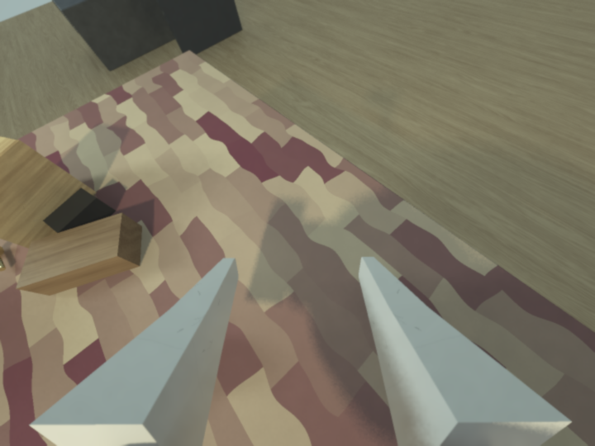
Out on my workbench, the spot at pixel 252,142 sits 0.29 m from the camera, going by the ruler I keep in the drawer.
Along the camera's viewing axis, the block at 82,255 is 0.21 m out.
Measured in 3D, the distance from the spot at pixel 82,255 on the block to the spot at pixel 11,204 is 0.09 m.
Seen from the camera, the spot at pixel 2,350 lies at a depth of 0.2 m.
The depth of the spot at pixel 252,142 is 0.29 m.
